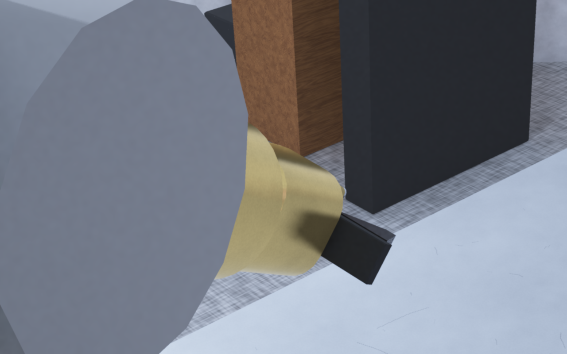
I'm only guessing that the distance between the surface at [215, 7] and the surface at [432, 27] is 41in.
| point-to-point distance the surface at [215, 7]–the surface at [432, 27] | 33.5in. |
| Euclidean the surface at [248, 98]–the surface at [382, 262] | 82.6in. |
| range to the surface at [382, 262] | 17in. |
